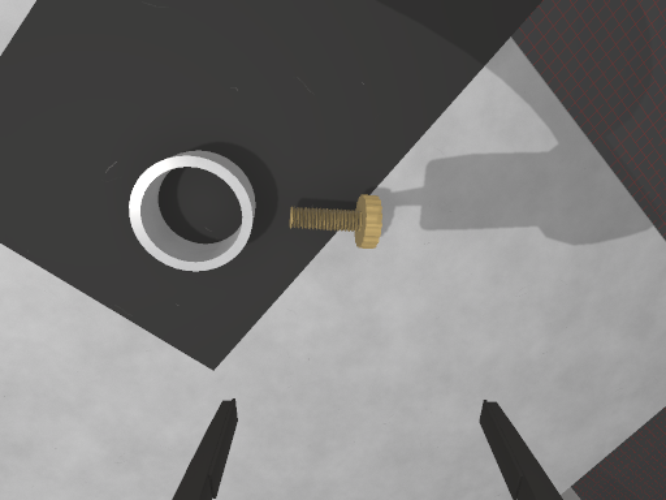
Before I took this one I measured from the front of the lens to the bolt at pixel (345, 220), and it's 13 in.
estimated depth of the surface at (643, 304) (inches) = 17
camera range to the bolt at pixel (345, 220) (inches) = 13
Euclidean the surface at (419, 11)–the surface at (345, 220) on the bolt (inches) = 7
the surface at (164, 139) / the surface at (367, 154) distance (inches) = 7
